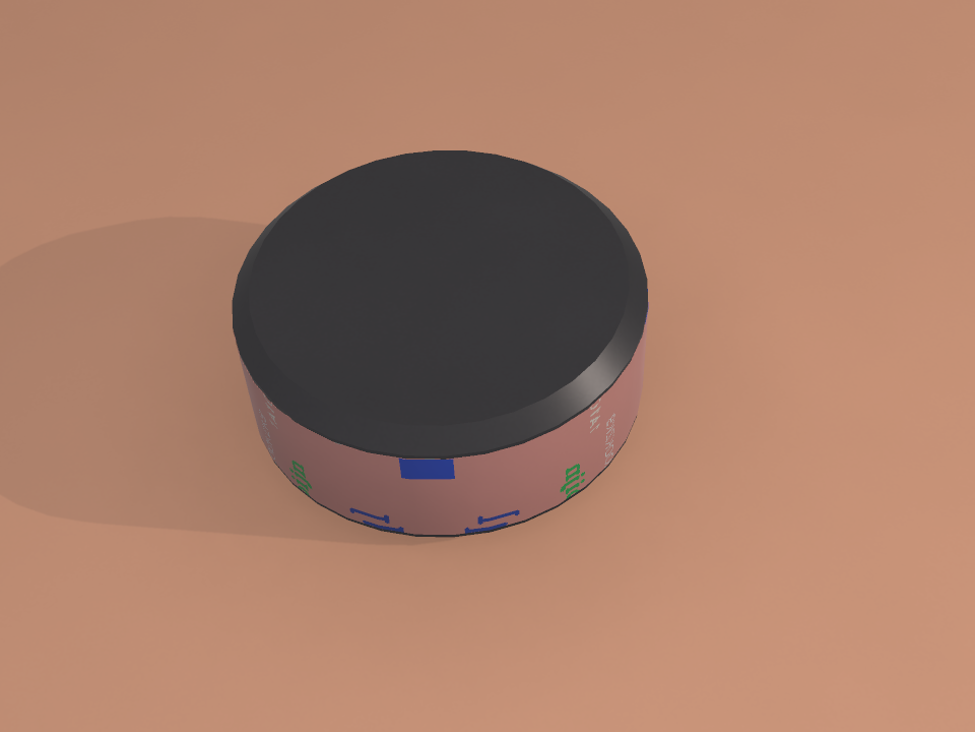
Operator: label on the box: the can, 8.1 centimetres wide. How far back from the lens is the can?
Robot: around 28 centimetres
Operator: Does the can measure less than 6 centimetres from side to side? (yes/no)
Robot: no
